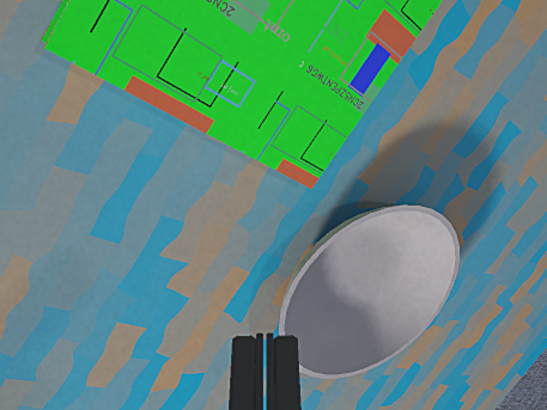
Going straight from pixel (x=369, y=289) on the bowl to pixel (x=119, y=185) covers 16 centimeters.
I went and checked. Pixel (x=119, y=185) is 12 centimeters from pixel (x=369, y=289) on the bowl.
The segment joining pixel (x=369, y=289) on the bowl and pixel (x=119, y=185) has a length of 12 centimeters.
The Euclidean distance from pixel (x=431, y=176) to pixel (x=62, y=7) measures 15 centimeters.
